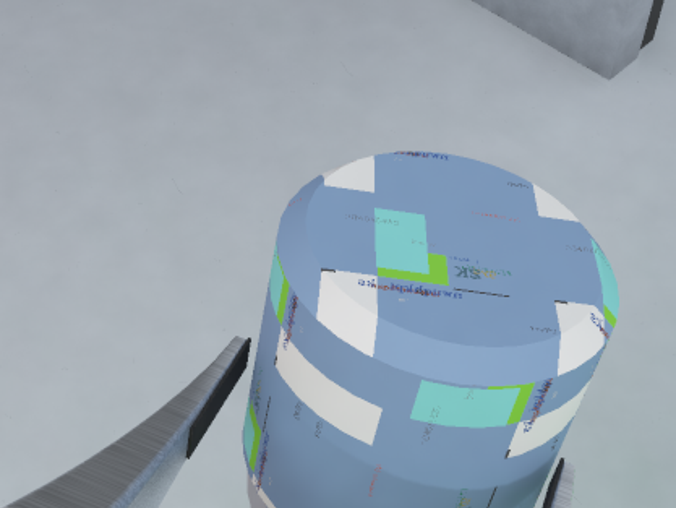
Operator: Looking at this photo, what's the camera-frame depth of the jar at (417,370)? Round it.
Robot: Roughly 0.26 m
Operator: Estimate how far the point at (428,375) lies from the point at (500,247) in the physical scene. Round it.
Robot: Roughly 0.05 m
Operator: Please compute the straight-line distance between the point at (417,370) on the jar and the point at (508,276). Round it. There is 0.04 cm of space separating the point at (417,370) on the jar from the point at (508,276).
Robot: Roughly 0.04 m. The 0.04 cm figure must have the wrong number or unit.
